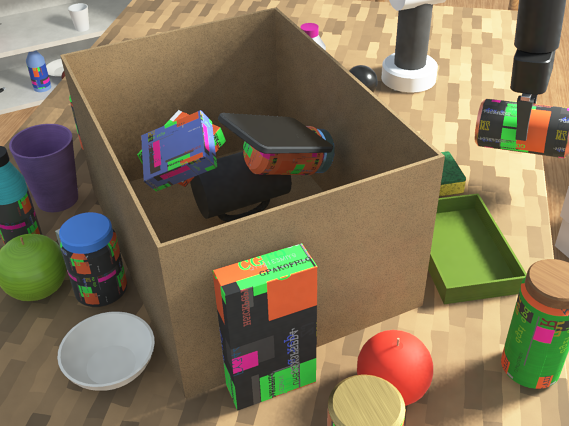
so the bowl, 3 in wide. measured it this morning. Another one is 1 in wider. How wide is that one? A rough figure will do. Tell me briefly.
That would be 4 in.

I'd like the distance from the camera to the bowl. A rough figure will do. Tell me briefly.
It's 24 in away.

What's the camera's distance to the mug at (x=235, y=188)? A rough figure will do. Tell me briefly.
It's 27 in away.

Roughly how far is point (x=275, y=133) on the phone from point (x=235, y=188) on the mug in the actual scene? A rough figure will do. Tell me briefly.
4 in

